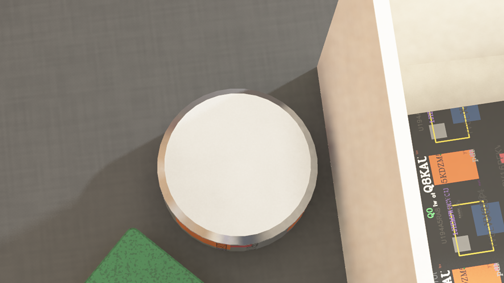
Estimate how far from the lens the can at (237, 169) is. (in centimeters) 48.2 cm
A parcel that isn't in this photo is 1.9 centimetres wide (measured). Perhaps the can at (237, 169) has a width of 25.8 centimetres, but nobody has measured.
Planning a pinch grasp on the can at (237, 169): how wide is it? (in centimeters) 8.4 cm
